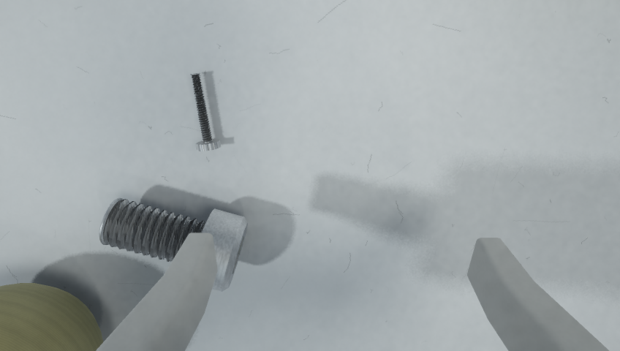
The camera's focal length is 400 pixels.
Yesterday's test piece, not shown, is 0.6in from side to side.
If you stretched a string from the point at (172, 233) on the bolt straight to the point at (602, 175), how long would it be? 7in.
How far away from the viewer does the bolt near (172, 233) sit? 6.1in.
